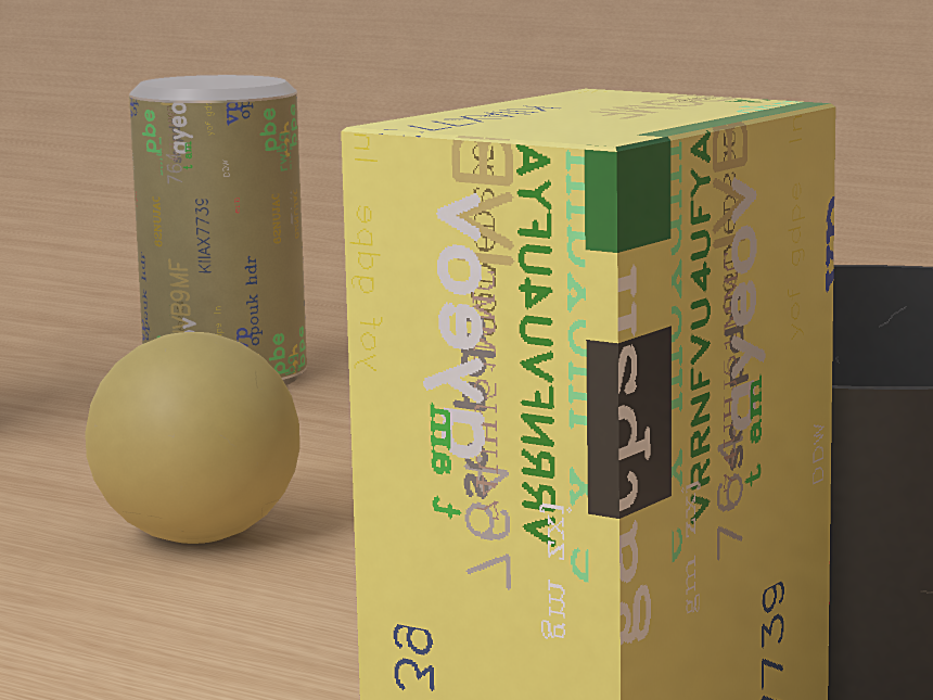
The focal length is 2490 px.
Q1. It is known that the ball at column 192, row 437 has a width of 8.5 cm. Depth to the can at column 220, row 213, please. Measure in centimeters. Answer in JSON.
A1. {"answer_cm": 127.4}

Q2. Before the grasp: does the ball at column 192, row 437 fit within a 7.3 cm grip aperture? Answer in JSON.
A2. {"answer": false}

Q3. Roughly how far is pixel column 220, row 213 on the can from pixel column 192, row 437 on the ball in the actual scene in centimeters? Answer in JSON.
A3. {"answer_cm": 31.6}

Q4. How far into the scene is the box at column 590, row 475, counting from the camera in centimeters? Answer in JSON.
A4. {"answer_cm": 64.2}

